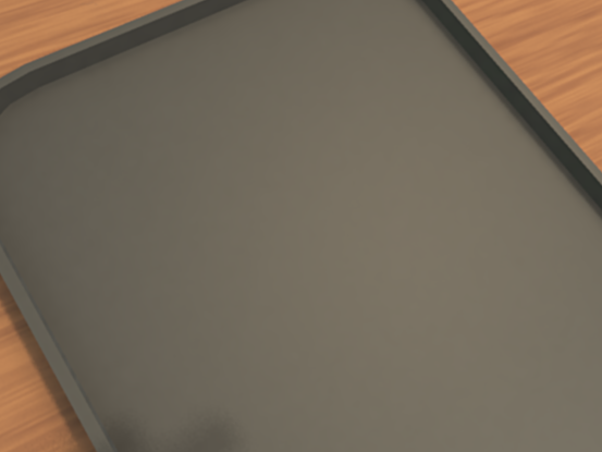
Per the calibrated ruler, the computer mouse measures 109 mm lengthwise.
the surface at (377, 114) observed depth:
255 mm.
